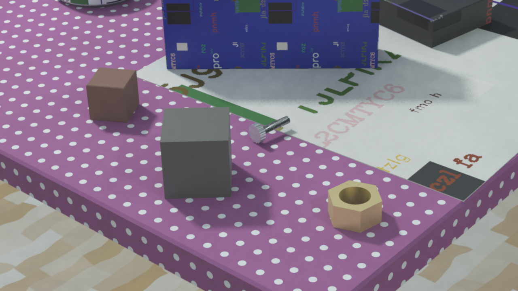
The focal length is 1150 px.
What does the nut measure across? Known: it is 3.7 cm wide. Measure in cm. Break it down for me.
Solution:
Real size = 3.7 cm, as given
So the width is 3.7 cm.
